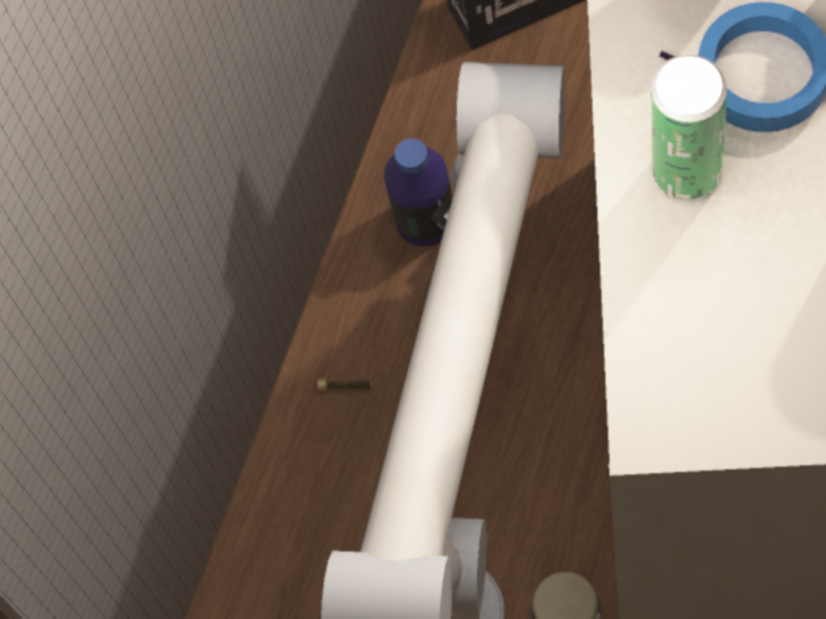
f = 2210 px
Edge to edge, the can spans 0.05 m.
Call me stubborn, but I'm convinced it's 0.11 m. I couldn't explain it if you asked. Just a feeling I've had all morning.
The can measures 0.05 m across.
